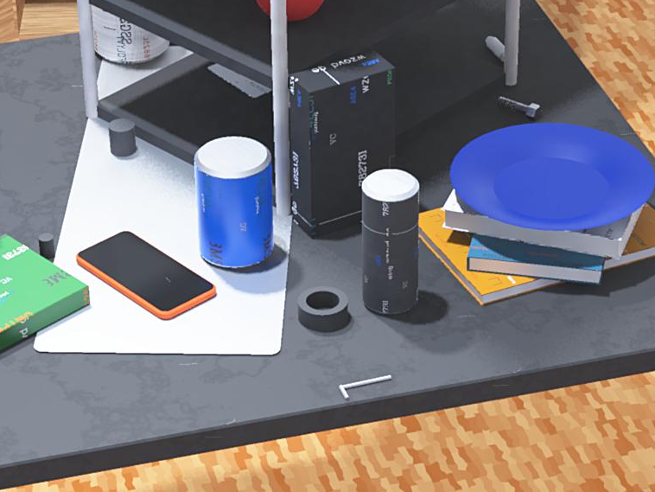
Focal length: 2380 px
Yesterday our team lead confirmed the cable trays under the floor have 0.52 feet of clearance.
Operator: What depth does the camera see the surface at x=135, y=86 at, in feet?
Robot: 8.5
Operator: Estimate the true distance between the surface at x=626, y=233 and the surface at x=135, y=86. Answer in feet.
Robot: 2
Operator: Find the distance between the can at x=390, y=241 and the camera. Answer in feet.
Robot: 7.2
